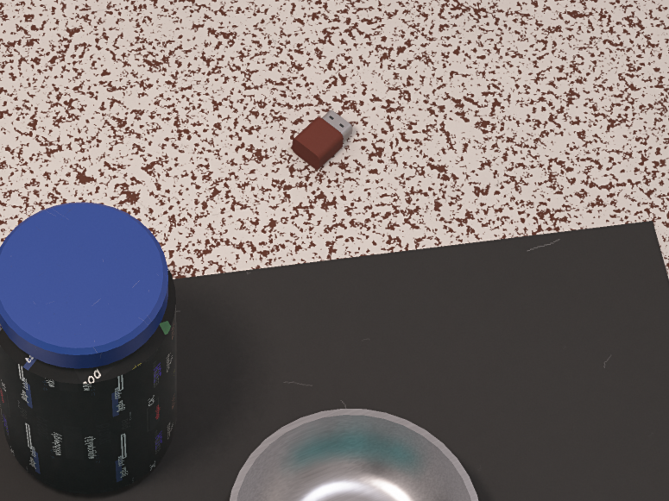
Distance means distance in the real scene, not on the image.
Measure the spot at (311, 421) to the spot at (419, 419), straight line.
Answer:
approximately 5.7 cm
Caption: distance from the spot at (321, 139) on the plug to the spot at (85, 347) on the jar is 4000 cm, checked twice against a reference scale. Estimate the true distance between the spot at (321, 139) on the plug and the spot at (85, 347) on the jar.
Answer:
Roughly 23 cm. The 4000 cm figure must have the wrong number or unit.
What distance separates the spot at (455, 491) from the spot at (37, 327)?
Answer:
approximately 20.2 cm
